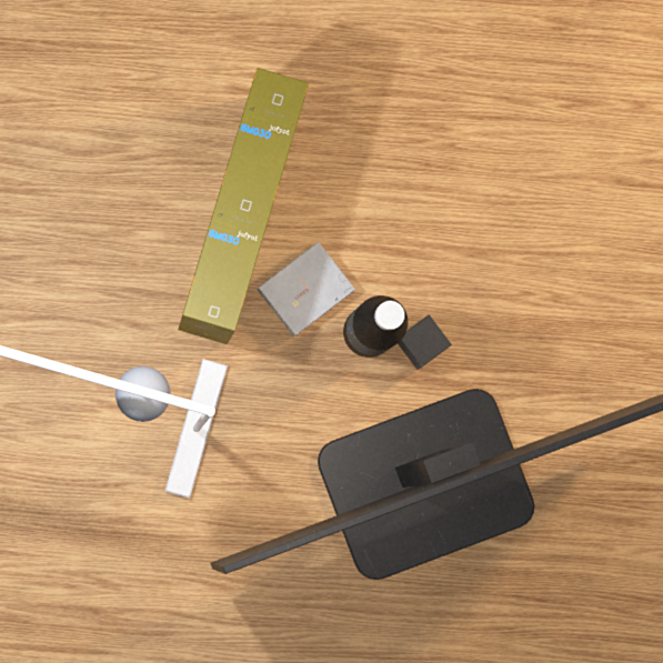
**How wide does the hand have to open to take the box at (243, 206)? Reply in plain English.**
My estimate is 0.06 m.

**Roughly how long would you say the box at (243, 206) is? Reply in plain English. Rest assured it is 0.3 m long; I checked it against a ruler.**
0.3 m.

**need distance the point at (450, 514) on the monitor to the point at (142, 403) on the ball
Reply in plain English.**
I get 0.53 m.

